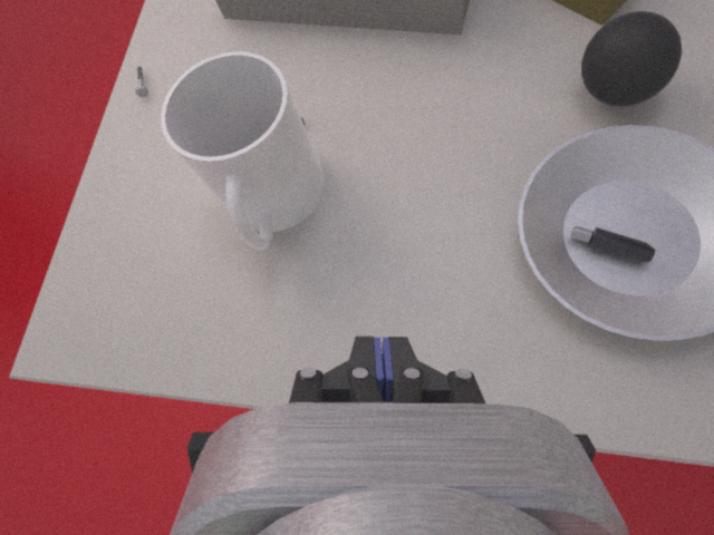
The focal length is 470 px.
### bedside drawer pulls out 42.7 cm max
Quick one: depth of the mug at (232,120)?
37.9 cm

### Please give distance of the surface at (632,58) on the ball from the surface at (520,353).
22.4 cm

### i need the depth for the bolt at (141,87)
46.1 cm

